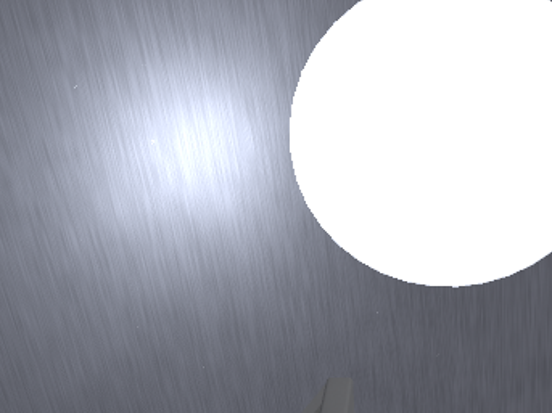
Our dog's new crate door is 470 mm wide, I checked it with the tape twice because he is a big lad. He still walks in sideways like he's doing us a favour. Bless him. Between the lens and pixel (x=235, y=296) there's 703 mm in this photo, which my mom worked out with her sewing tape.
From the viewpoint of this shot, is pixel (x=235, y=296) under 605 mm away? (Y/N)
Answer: N
